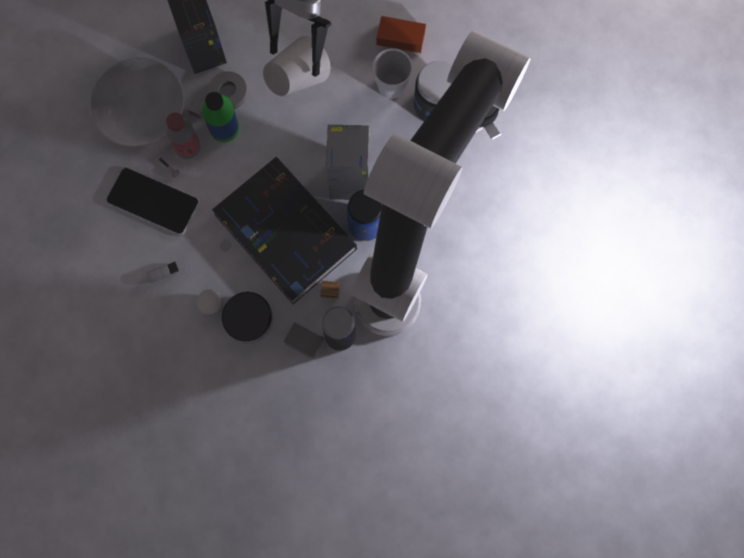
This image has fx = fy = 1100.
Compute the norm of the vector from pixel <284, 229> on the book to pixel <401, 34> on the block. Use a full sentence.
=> The straight-line distance between pixel <284, 229> on the book and pixel <401, 34> on the block is 42 centimetres.
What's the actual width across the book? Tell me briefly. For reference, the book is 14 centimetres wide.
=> The book measures 14 centimetres across.
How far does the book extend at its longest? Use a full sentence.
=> The span of the book along its longest direction is 21 centimetres.
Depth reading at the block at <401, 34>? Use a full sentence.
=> The distance between the lens and the block at <401, 34> is 192 centimetres.
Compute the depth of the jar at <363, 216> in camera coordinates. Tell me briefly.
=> The depth of the jar at <363, 216> is 173 centimetres.
